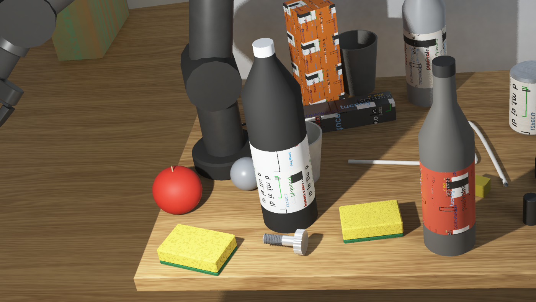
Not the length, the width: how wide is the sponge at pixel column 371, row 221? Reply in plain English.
Something like 0.06 meters.
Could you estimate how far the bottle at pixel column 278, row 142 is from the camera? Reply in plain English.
Around 1.26 meters.
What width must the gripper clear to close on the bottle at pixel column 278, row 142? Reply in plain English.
It measures about 0.09 meters.
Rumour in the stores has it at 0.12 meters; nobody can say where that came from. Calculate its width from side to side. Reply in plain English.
It measures about 0.09 meters.
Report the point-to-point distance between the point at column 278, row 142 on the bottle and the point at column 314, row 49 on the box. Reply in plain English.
Looks like 0.37 meters.
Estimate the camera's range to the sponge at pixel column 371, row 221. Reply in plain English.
1.3 meters or so.
